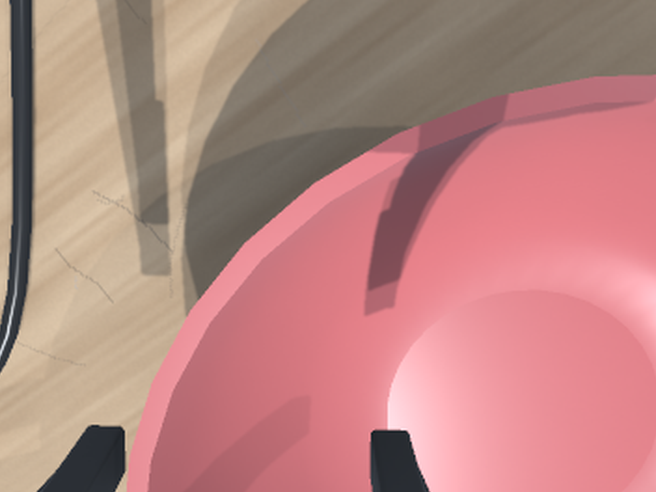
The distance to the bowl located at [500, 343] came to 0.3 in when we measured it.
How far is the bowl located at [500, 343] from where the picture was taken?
About 5 in, going by the photo. Is 0.3 in a typo?

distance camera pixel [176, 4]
roughly 4.5 in

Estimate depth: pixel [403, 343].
roughly 5 in

